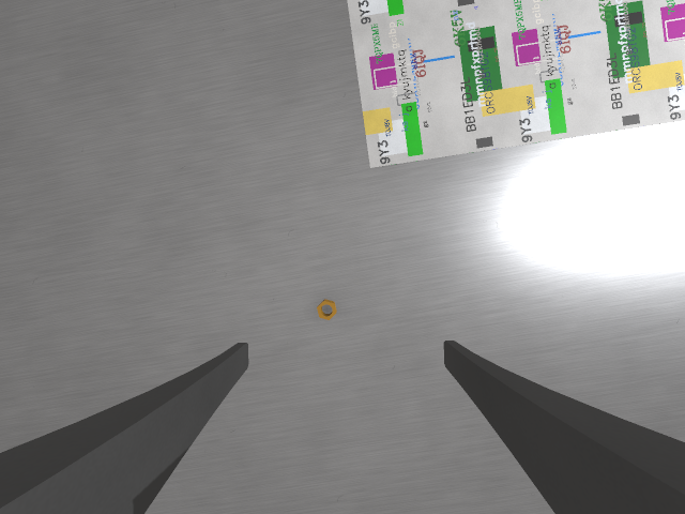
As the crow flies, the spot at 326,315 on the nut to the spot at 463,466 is 152 millimeters.
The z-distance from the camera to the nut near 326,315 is 174 millimeters.
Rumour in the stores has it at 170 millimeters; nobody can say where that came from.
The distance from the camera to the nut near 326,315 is 174 millimeters.
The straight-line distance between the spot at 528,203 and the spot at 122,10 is 336 millimeters.
